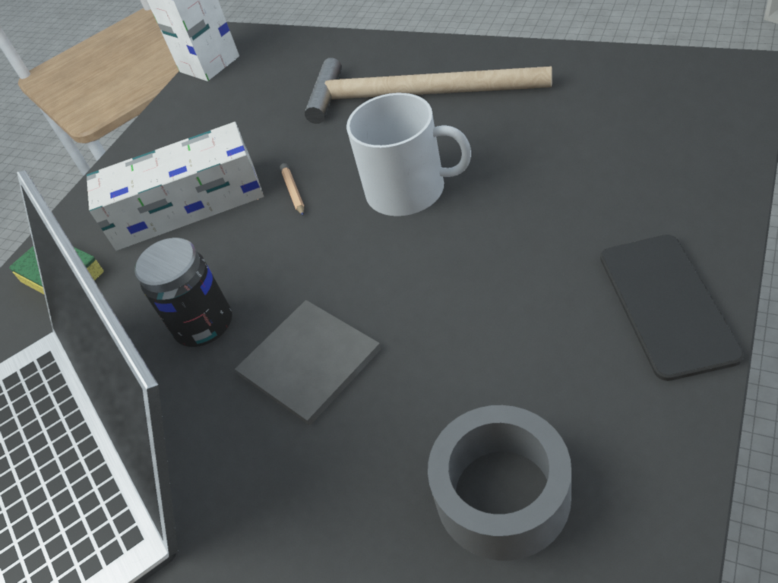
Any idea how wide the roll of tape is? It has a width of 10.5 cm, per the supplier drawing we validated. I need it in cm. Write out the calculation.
Physical span: about 10.5 cm (from the question)
No estimate is needed, so the answer is 10.5 cm.
